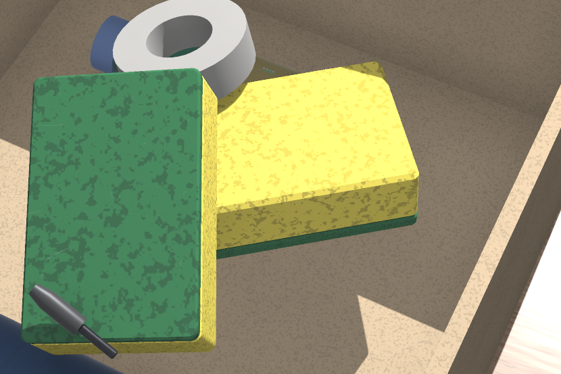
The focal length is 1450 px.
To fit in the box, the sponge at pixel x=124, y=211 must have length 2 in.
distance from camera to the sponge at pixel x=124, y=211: 23 in.
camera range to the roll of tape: 27 in.
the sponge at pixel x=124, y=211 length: 5 in.
